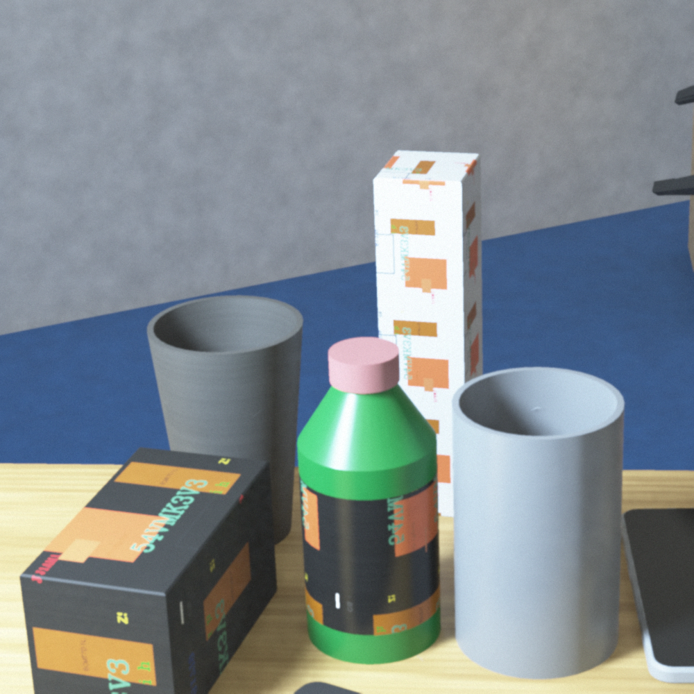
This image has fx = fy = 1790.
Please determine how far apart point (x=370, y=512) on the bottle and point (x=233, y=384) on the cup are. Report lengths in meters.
0.113 m.
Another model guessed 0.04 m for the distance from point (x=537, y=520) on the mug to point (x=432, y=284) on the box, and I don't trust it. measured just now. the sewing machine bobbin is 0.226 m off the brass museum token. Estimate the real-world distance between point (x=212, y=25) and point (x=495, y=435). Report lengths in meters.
2.754 m.
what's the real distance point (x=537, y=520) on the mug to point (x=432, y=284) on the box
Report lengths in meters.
0.16 m.
